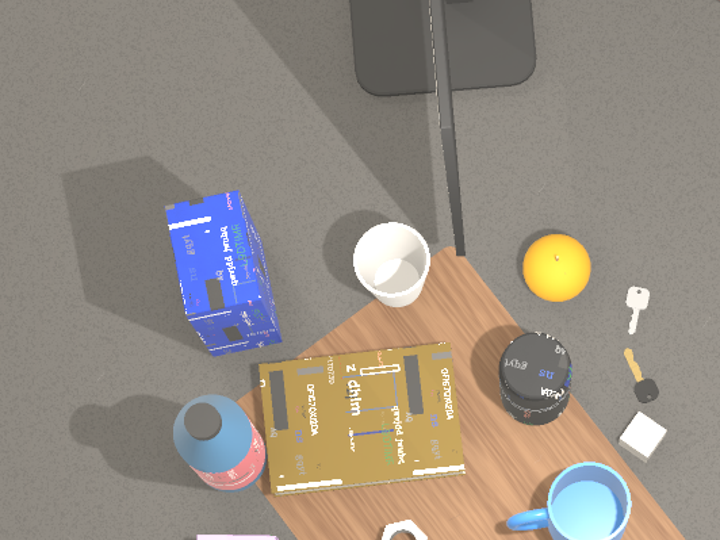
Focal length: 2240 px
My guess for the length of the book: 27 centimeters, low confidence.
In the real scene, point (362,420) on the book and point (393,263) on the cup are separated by 15 centimeters, point to point.
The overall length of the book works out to 17 centimeters.
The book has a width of 12 centimeters.
